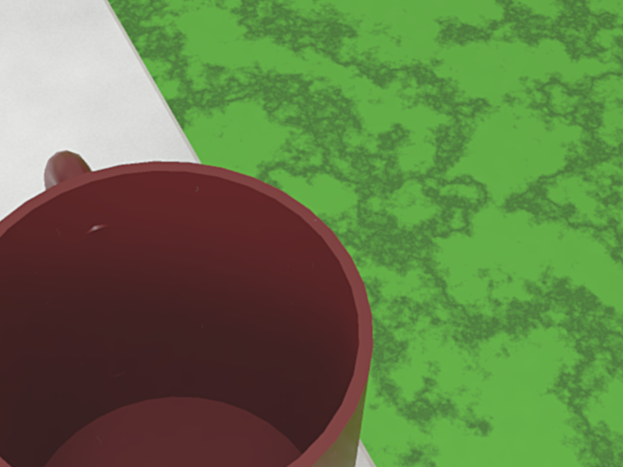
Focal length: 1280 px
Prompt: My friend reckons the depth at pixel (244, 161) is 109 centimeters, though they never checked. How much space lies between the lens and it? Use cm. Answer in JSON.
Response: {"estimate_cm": 138.1}

